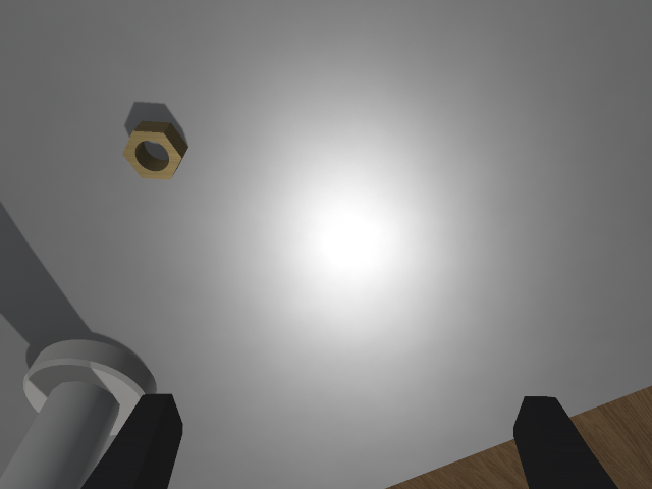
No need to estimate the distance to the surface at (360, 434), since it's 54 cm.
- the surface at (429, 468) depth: 57.9 cm
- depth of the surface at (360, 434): 54 cm
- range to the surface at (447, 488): 253.3 cm
